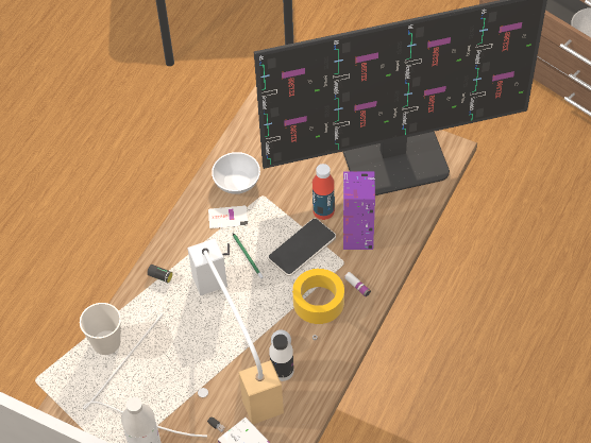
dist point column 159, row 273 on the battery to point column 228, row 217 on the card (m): 0.2
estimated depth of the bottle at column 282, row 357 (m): 2.8
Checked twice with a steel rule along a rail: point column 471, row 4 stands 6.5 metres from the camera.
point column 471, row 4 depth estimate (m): 6.5
